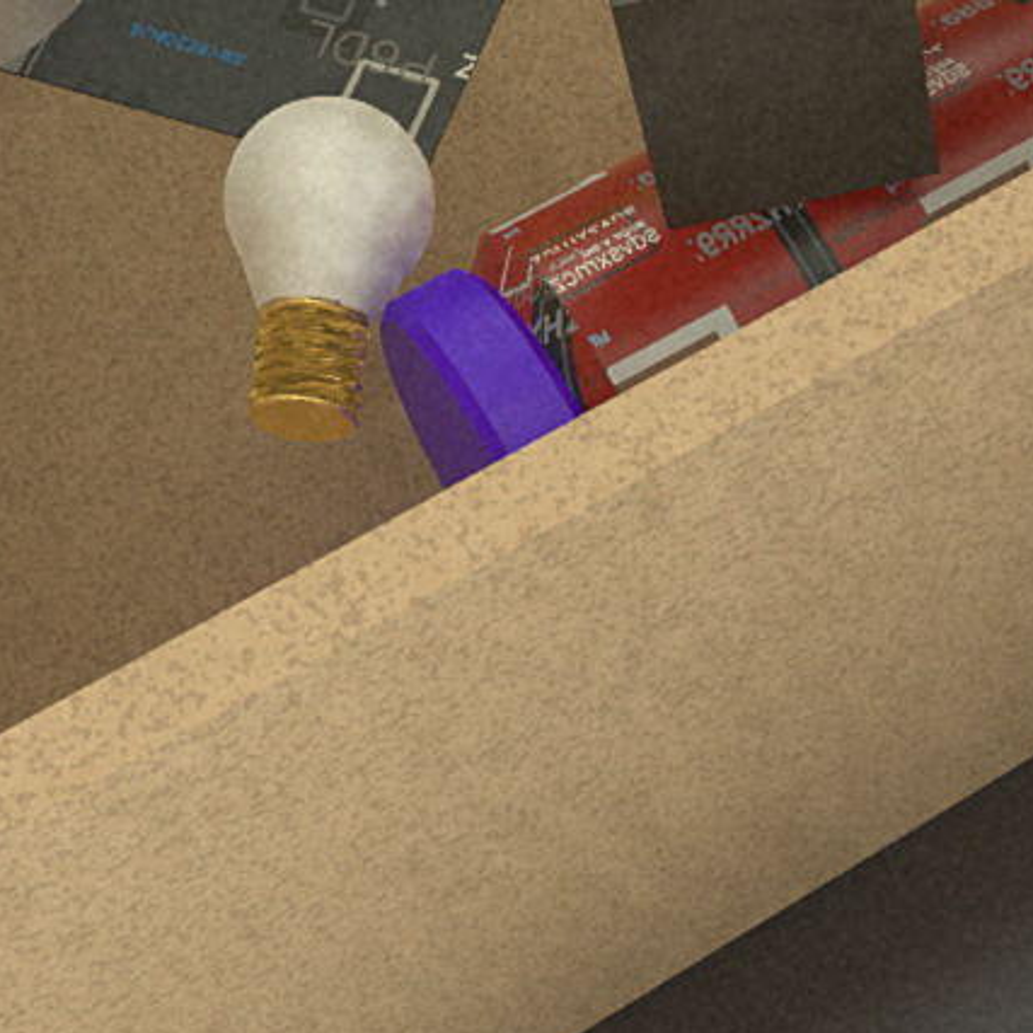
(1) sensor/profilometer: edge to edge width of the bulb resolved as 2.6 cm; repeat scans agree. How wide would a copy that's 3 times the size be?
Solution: 7.8 cm
